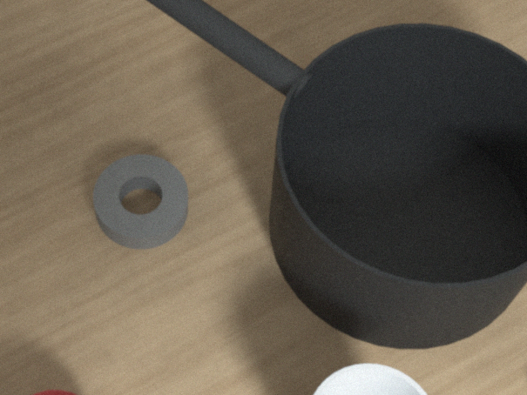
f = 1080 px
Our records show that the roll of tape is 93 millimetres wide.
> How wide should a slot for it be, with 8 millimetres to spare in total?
101 millimetres
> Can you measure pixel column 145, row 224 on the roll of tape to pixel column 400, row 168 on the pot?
About 272 millimetres
